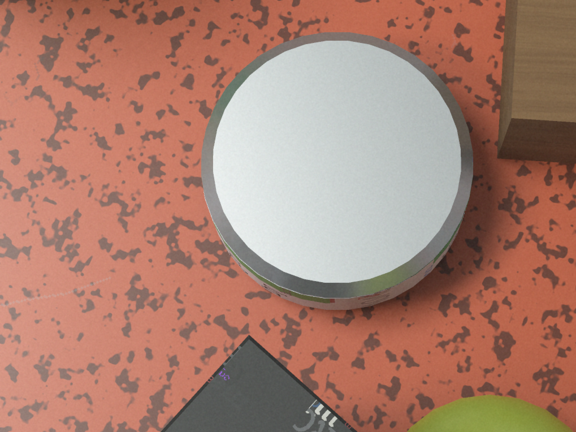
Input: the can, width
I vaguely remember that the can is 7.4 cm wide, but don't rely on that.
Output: 8.4 cm
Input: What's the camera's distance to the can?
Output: 56.9 cm
